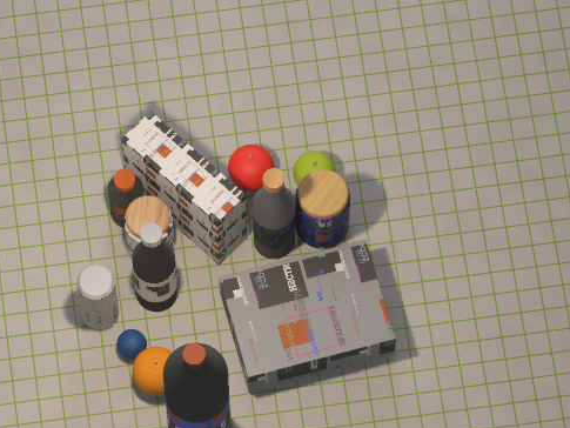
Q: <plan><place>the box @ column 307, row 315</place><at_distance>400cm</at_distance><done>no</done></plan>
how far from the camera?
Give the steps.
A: Physical size ≈ 21.7 cm
Edges: (233, 334), (382, 295)
Size in pixels = sqrt((382 - 233)^2 + (334 - 295)^2) = 154 px
Focal length ≈ 3450 px
Distance = focal length * physical size / size in pixels = 3450 * 21.7 / 154 = 486.1 cm
